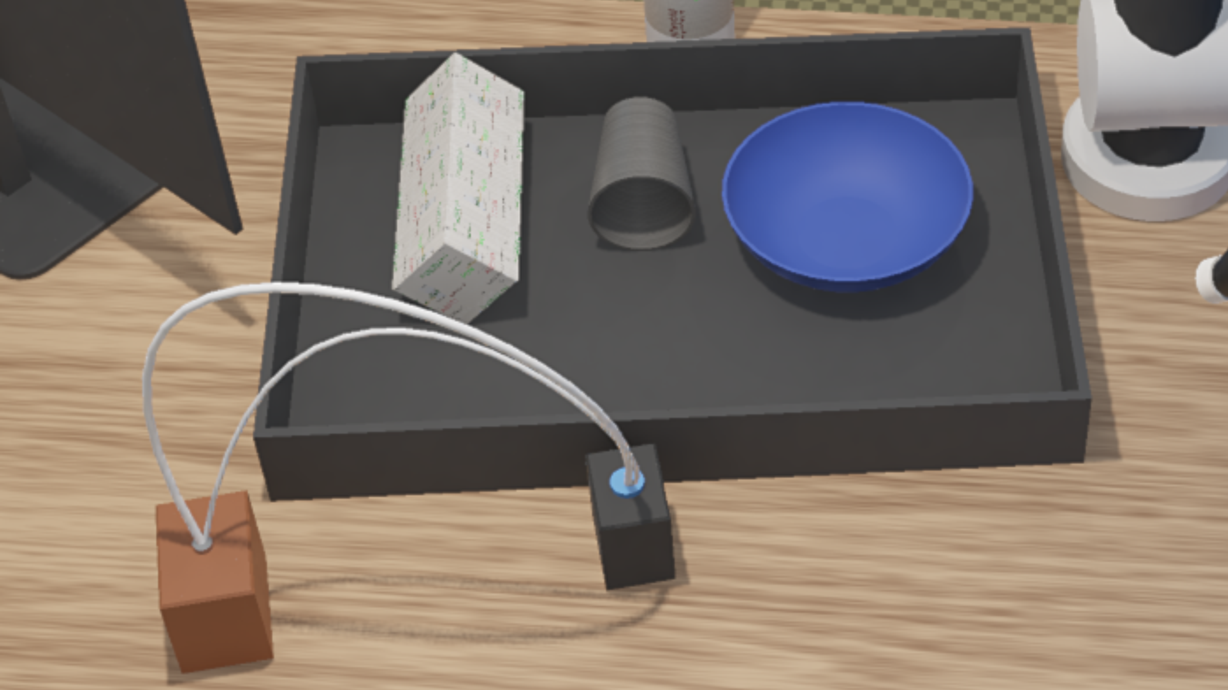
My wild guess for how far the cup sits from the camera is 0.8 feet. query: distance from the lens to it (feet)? ~6.7 feet.
